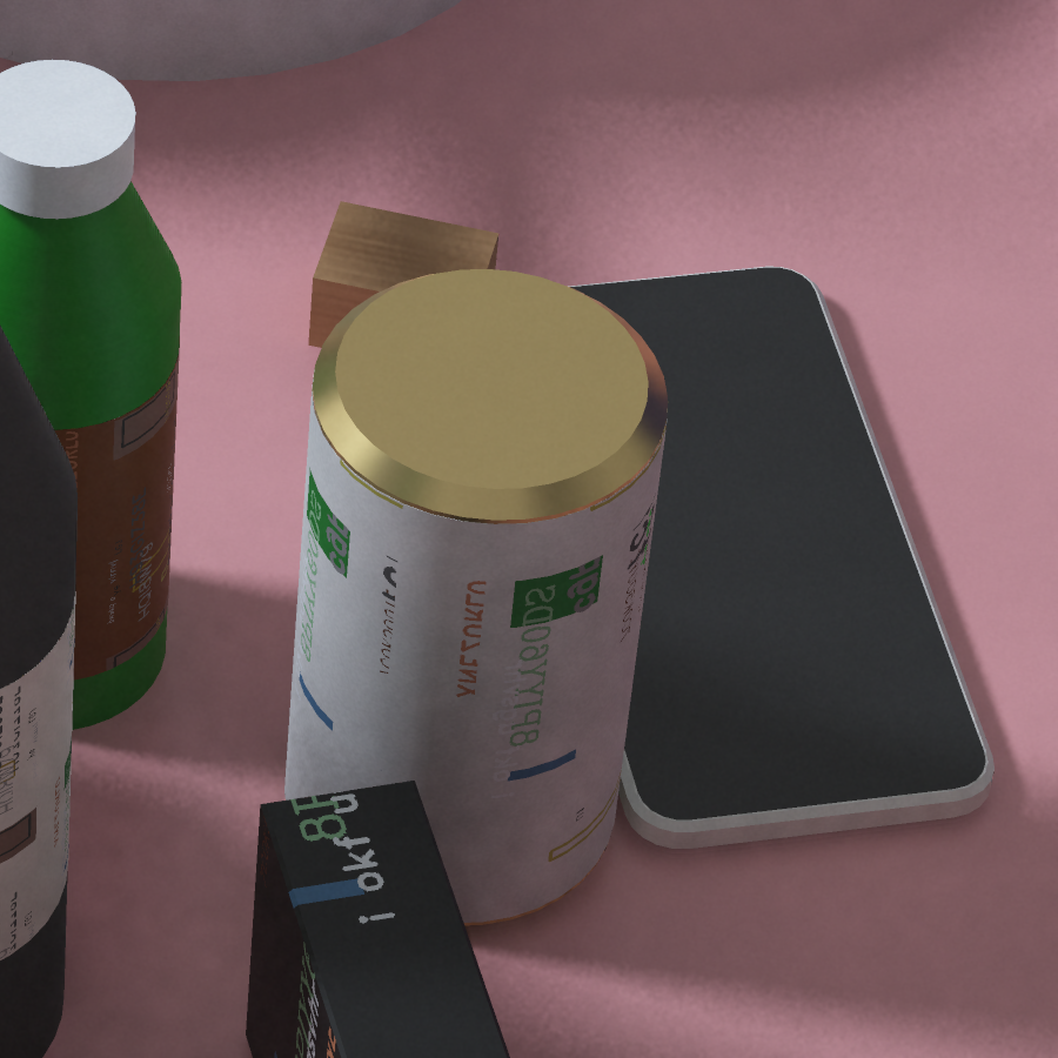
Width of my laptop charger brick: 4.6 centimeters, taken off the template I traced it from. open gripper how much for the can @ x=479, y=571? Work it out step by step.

Depth ≈ 108.7 cm
Edge pixels: (300, 573), (641, 617)
Size in the image = sqrt((641 - 300)^2 + (617 - 573)^2) = 344 px
Focal length ≈ 5750 px
Actual size = depth * size in the image / focal length = 108.7 * 344 / 5750 = 6.5 cm
